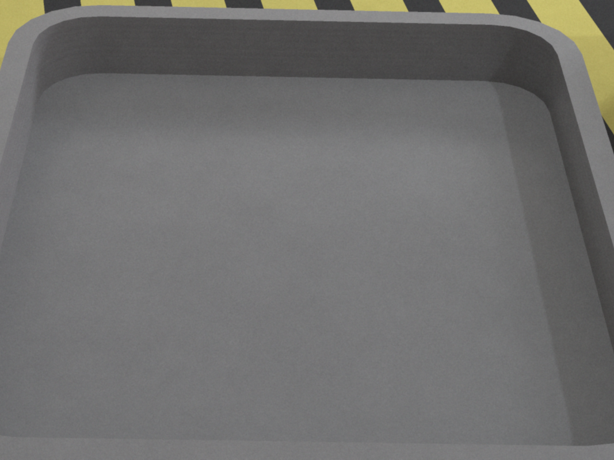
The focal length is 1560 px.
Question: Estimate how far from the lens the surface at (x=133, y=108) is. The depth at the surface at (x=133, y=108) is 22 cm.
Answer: The camera is 22 cm from the surface at (x=133, y=108).

